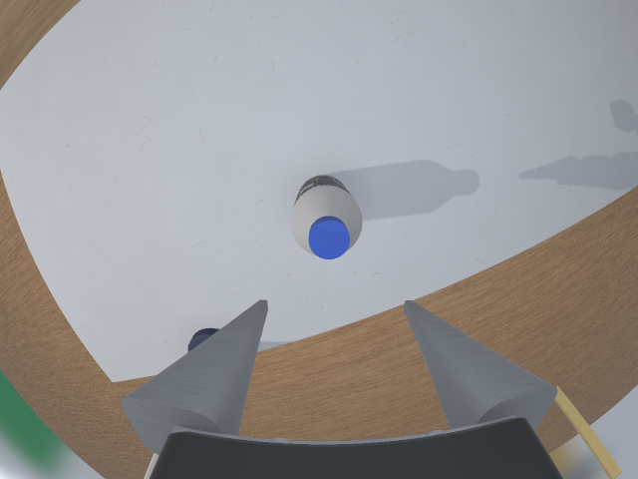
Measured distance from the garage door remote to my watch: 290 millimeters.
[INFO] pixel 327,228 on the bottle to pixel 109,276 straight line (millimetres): 391
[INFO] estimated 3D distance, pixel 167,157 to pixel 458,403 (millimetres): 383
